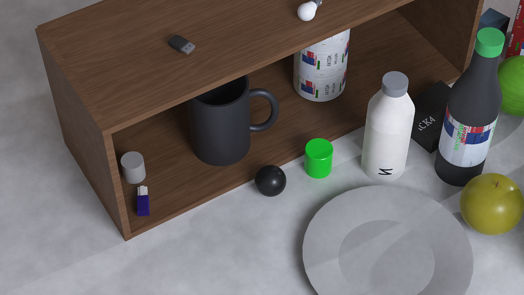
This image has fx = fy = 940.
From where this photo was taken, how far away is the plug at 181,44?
The camera is 104.5 cm from the plug at 181,44.
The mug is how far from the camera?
Close to 113.2 cm.
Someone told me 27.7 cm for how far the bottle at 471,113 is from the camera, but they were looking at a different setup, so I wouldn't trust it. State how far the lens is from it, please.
Somewhere near 107.9 cm.
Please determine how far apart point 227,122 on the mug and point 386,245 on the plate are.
About 24.1 cm apart.
